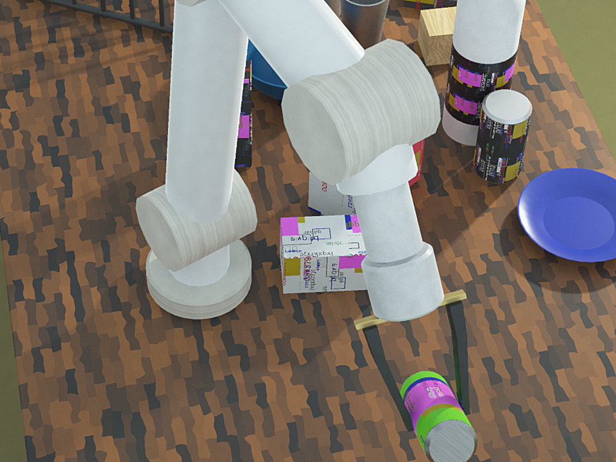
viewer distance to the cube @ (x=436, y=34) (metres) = 2.19
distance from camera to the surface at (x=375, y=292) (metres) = 1.47
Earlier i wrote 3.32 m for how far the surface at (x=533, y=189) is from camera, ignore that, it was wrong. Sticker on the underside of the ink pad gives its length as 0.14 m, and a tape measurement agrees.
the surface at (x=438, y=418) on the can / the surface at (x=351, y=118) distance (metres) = 0.32
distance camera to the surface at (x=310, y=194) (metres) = 2.01
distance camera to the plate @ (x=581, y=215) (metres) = 2.03
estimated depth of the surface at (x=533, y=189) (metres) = 2.04
